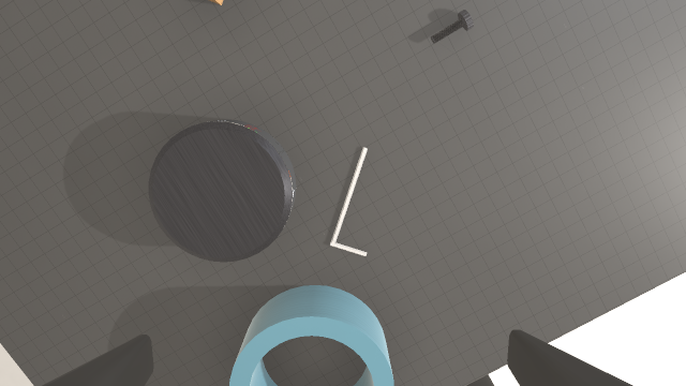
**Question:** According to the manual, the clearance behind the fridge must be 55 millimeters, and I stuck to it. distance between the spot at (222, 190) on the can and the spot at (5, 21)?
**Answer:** 171 millimeters.

